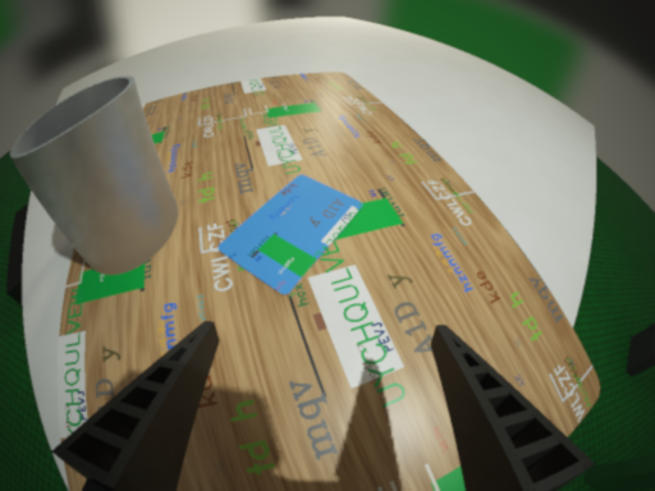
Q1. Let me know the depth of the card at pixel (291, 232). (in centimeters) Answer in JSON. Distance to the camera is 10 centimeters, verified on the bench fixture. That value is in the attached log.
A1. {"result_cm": 10}

